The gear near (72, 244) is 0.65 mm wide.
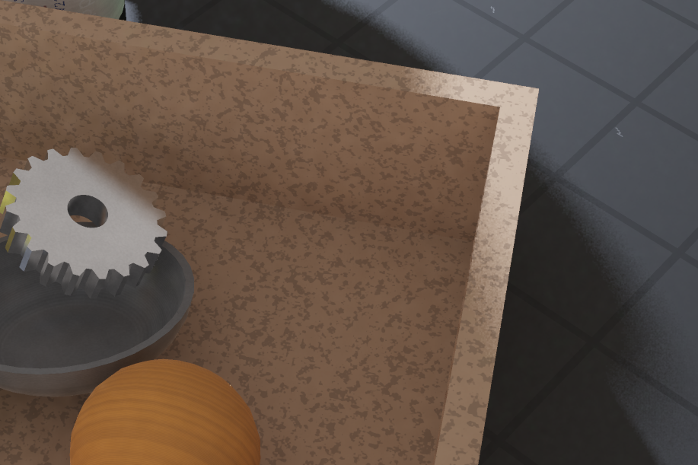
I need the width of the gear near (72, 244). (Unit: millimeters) Roughly 57 mm. The 0.65 mm figure must have the wrong number or unit.
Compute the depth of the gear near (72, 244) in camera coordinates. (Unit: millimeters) about 483 mm
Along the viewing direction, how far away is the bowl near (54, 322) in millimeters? about 512 mm
